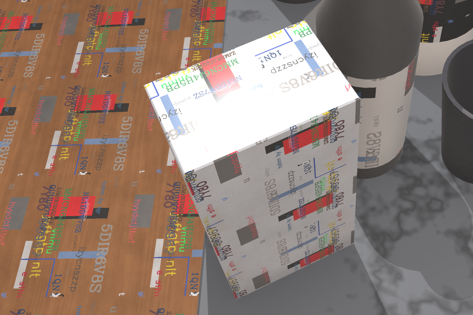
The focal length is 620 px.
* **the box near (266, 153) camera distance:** 29.3 cm
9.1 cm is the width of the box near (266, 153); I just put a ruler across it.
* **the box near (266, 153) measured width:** 9.1 cm
